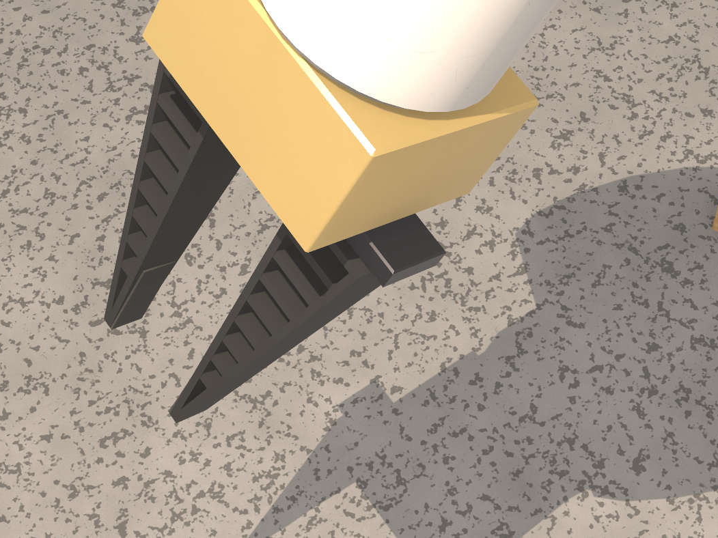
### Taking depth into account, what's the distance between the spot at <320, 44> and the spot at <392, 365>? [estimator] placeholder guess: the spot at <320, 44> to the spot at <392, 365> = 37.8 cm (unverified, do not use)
52.6 cm.

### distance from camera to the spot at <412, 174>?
31.3 cm.

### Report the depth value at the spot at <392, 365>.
80.6 cm.

